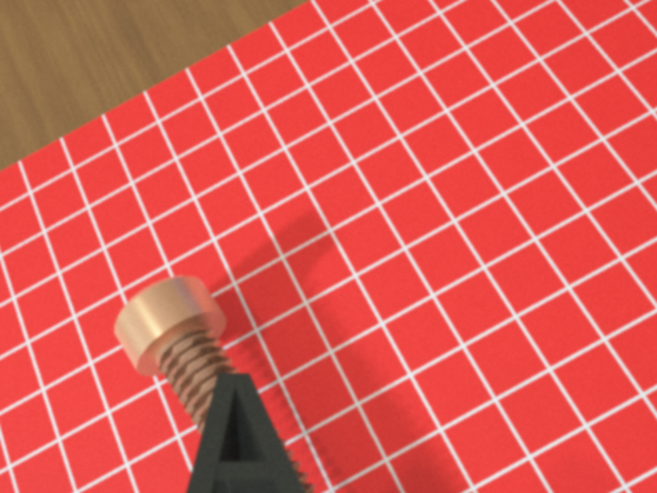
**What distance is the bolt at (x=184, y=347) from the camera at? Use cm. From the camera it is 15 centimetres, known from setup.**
15

